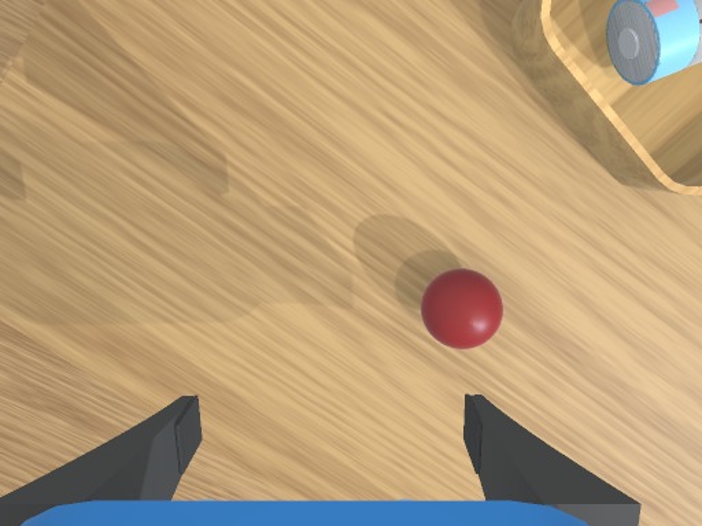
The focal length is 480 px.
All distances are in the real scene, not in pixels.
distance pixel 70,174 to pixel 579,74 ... 21 cm
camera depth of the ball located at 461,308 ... 19 cm
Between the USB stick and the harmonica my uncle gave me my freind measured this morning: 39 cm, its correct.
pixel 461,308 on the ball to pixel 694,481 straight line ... 17 cm
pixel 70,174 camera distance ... 21 cm
